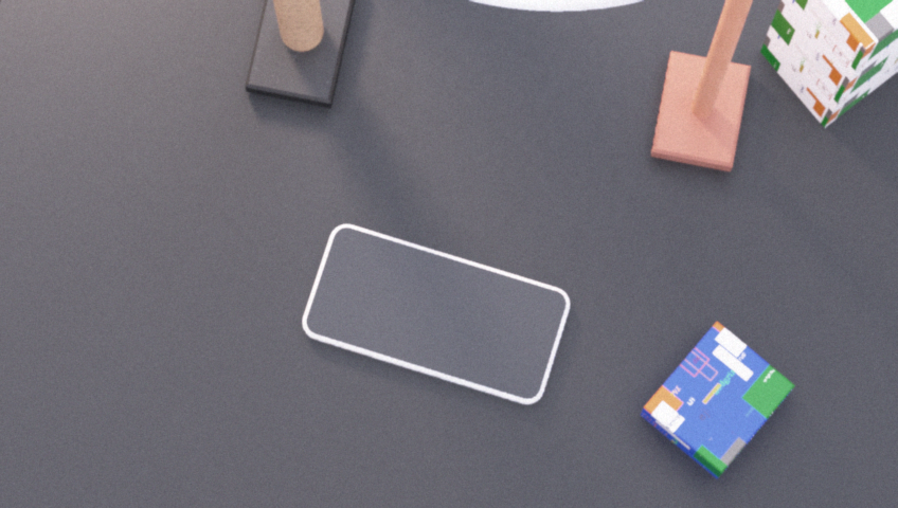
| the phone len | 0.16 metres. |
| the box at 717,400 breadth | 0.06 metres. |
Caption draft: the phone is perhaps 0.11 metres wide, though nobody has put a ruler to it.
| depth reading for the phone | 1.57 metres. |
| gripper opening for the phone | 0.08 metres. |
